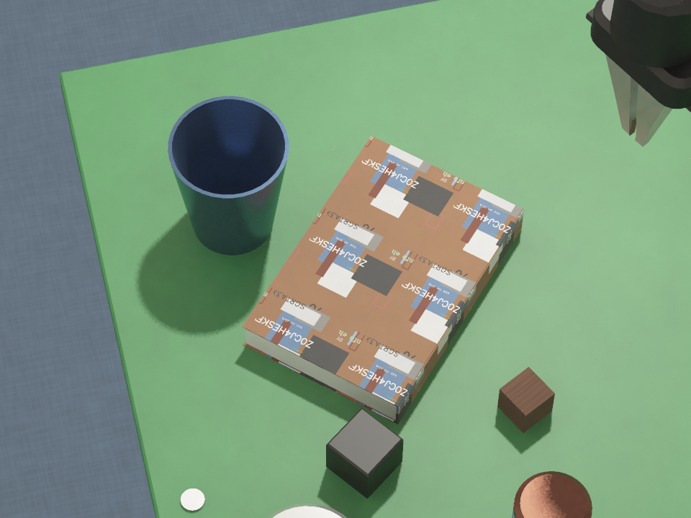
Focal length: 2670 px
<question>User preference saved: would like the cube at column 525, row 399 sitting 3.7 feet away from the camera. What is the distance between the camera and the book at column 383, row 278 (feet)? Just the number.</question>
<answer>6.6</answer>
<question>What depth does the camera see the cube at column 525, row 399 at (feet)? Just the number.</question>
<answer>6.4</answer>
